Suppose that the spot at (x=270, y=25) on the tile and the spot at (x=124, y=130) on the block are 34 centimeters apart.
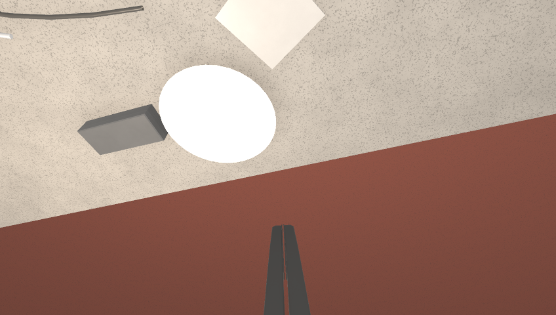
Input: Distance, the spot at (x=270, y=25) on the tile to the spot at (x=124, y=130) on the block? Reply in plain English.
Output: It's 34 centimeters.
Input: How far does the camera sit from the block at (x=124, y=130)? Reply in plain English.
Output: 53.2 centimeters.
